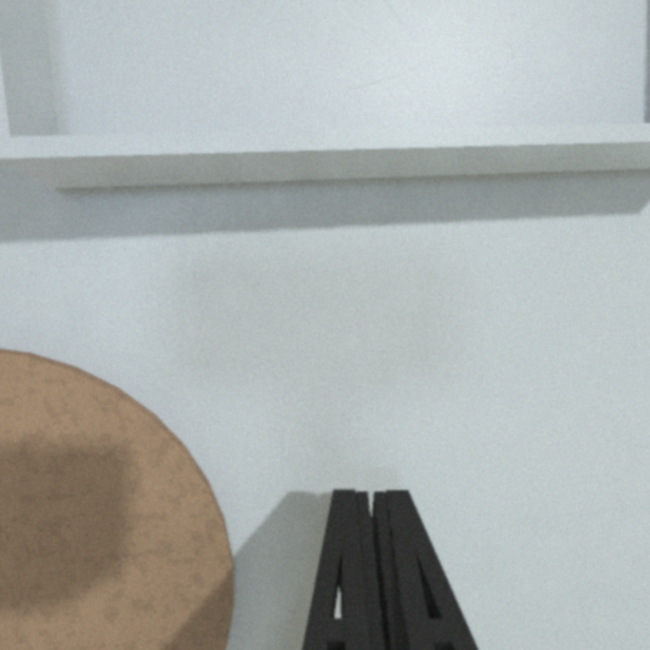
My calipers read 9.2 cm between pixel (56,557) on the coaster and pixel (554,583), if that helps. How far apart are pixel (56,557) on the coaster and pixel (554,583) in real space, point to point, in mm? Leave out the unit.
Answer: 92
